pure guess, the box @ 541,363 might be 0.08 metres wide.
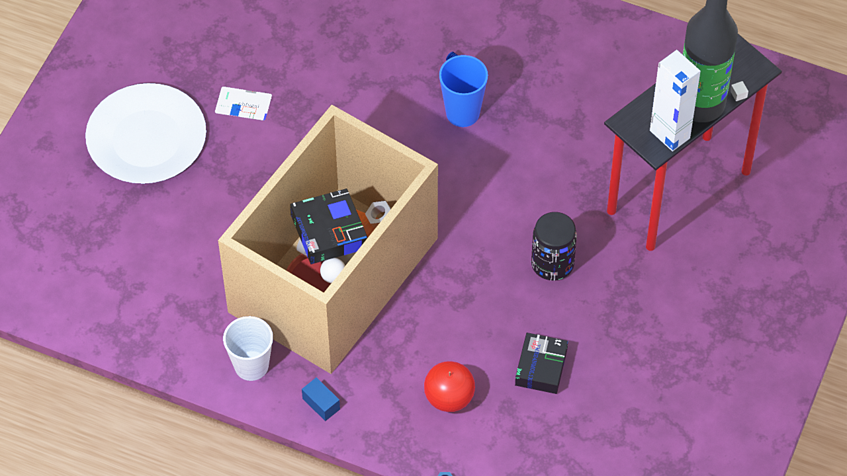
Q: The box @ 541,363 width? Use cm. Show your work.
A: Distance ≈ 397.5 cm
Edges: (520, 358), (563, 368)
Span in pixels = √((563 - 520)² + (368 - 358)²) = 44 px
Focal length ≈ 2560 px
Actual span = distance × span in pixels / focal length = 397.5 × 44 / 2560 = 6.8 cm
